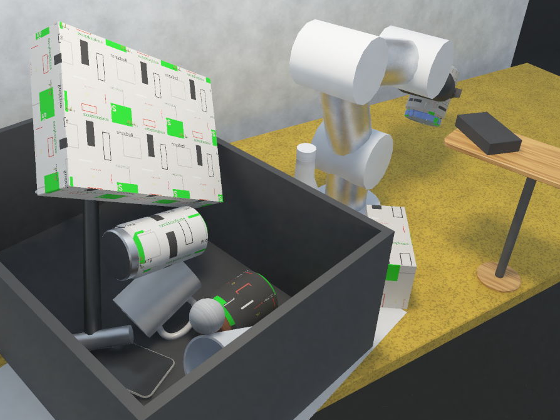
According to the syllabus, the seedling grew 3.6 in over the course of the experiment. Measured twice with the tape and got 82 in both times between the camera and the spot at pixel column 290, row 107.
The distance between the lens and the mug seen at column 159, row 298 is 45.8 in.
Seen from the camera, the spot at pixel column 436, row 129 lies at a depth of 80.2 in.
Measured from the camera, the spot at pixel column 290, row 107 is 82 in away.
